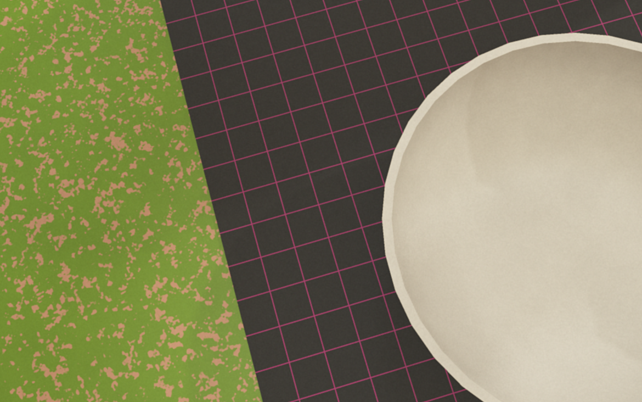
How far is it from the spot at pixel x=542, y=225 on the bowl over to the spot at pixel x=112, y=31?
About 18.7 cm, straight-line.
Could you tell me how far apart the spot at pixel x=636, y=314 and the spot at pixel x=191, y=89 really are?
Looks like 18.5 cm.
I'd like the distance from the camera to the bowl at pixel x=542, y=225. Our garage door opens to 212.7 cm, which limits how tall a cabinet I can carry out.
Maybe 23.2 cm.
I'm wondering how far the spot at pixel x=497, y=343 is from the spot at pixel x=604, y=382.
~3.6 cm
